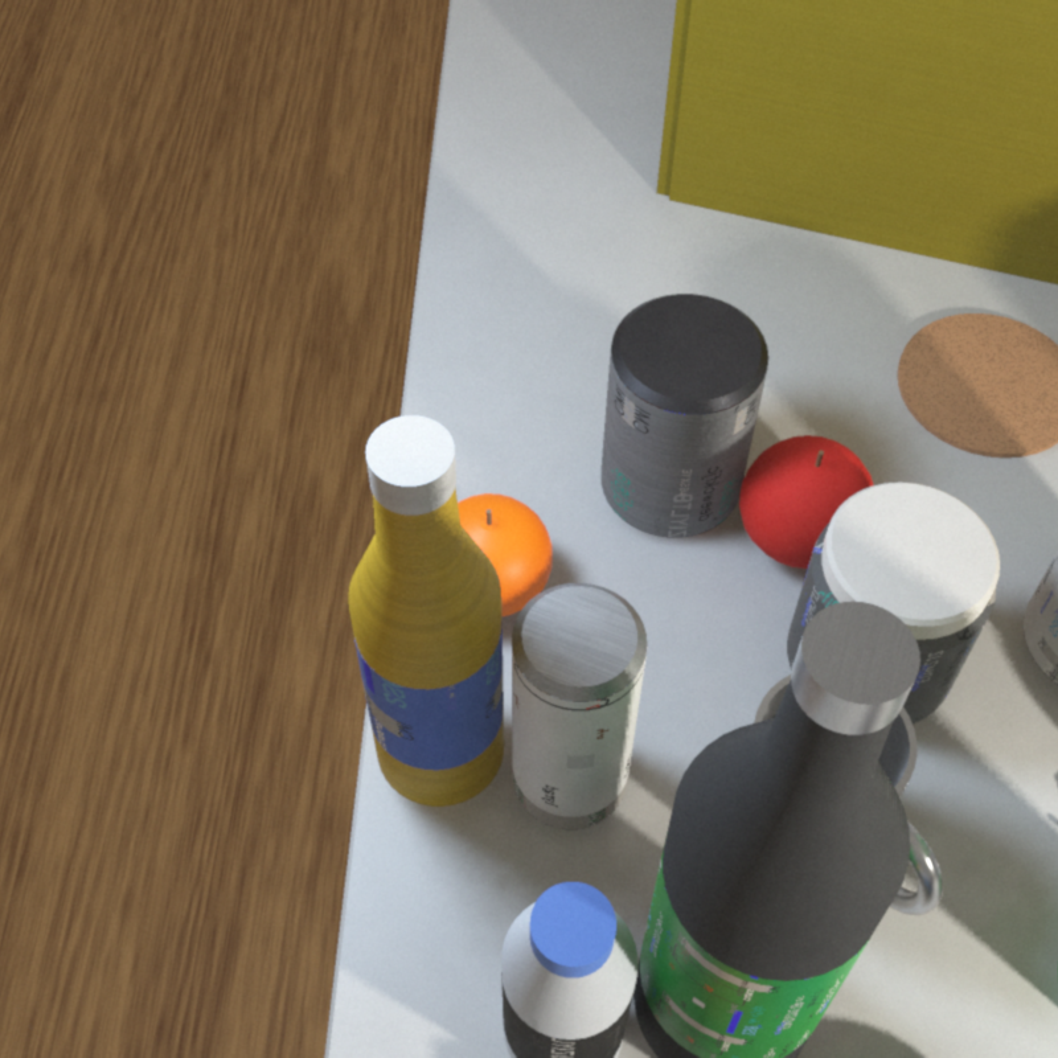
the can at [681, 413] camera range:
662 millimeters
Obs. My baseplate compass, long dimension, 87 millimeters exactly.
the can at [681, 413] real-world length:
123 millimeters
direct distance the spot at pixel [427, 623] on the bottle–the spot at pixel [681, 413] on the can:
184 millimeters
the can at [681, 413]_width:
71 millimeters
